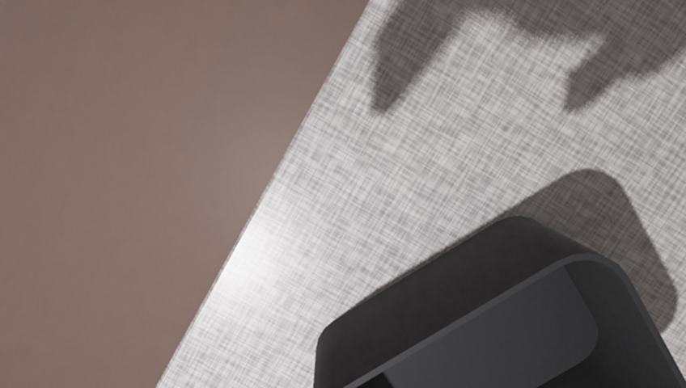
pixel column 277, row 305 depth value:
30.6 centimetres
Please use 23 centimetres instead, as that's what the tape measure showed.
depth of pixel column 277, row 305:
23 centimetres
